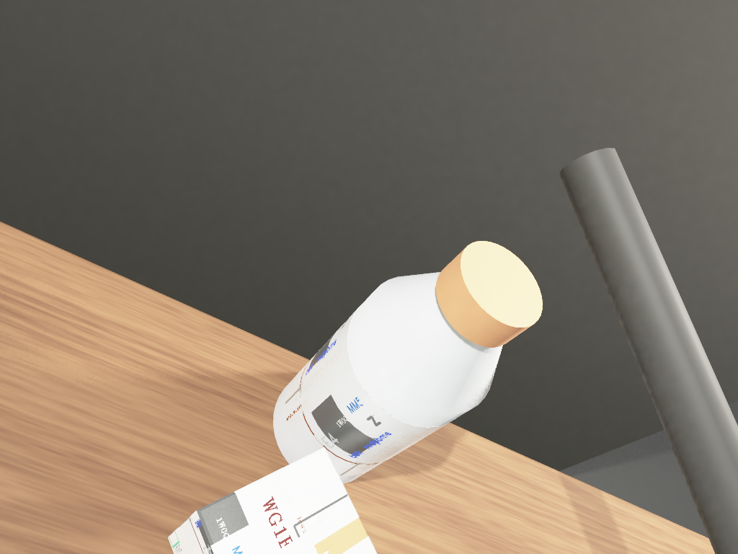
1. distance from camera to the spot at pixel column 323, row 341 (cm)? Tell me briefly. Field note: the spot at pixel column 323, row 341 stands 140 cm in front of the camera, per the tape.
140 cm from the camera.
